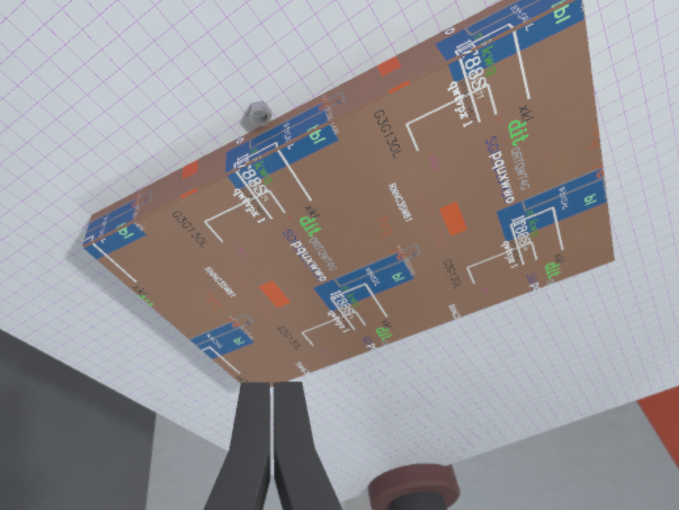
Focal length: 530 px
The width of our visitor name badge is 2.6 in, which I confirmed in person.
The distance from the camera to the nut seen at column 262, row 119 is 9.3 in.
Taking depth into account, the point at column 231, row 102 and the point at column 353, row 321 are 5.7 in apart.
